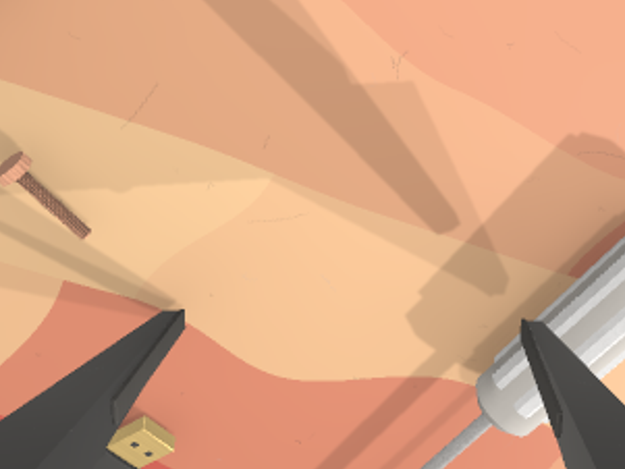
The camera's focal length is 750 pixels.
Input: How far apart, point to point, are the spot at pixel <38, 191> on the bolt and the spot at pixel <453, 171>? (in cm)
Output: 8.4
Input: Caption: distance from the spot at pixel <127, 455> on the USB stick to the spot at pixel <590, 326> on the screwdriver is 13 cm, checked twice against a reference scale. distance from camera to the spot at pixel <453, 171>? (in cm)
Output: 16.9
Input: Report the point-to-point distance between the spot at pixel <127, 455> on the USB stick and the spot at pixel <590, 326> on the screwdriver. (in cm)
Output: 13
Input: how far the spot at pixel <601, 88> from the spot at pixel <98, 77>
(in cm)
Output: 10.5
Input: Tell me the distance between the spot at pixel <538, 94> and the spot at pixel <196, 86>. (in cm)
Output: 7.3
